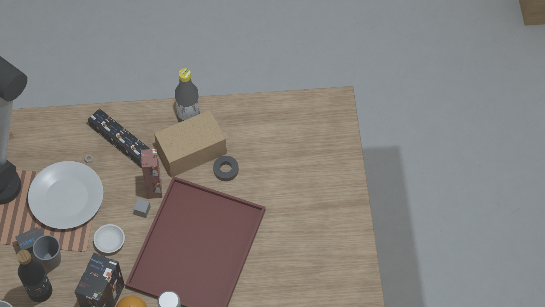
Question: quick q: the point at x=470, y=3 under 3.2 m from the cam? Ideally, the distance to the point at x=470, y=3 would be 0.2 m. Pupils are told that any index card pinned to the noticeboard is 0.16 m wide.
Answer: nope

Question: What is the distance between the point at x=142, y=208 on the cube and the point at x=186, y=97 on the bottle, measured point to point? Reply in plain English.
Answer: They're about 0.3 m apart.

